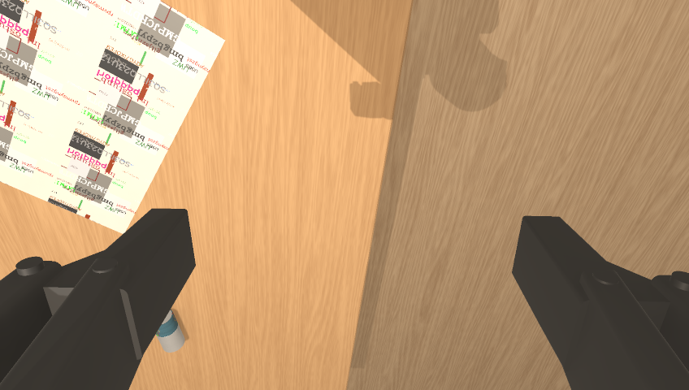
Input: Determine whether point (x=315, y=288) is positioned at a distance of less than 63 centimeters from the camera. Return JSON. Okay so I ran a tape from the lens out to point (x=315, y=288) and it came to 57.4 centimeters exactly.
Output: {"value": true}
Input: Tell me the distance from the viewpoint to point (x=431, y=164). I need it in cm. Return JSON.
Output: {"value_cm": 126.3}
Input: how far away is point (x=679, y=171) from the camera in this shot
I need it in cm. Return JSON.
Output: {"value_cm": 128.9}
